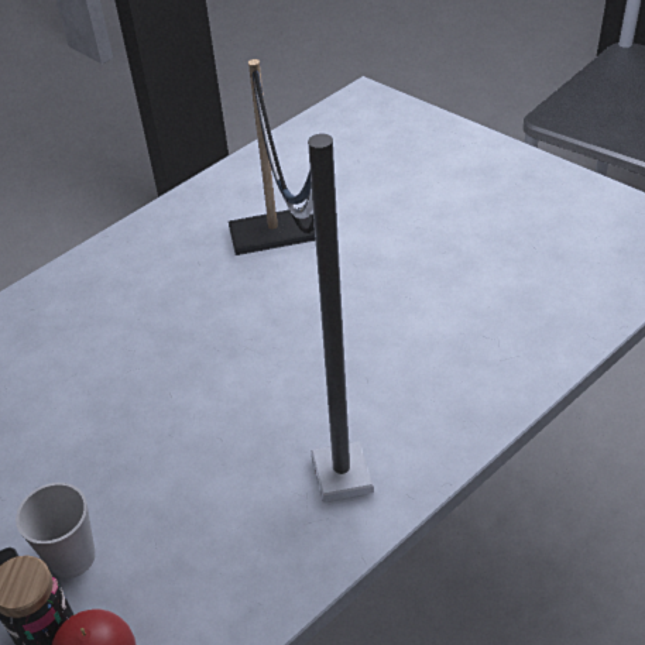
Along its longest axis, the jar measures 84 mm.
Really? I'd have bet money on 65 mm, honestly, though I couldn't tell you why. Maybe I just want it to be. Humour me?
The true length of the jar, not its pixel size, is 84 mm.
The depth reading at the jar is 798 mm.
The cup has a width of 93 mm.
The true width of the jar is 57 mm.
